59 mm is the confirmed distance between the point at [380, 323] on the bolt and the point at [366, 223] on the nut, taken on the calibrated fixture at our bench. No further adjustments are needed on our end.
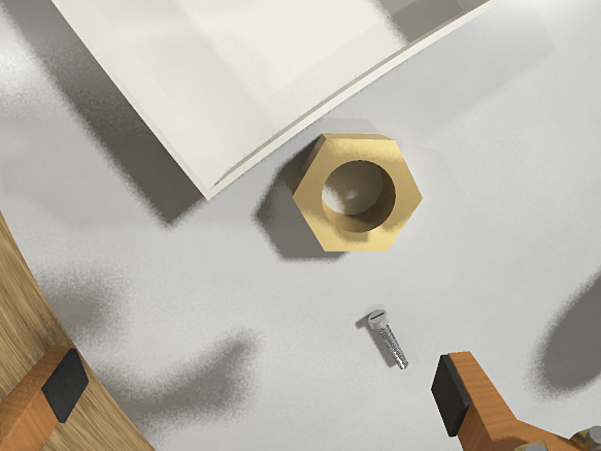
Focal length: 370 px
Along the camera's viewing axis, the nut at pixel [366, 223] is 166 mm out.
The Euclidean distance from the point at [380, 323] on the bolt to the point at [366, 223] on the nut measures 59 mm.
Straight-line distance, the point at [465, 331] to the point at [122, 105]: 231 mm.
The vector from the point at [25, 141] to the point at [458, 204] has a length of 240 mm.
